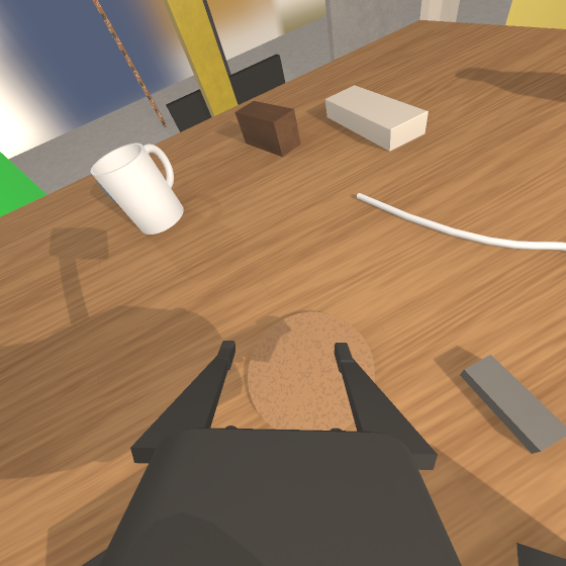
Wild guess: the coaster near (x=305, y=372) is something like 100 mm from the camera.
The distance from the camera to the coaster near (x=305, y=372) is 199 mm.
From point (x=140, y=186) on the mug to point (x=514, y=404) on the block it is 380 mm.
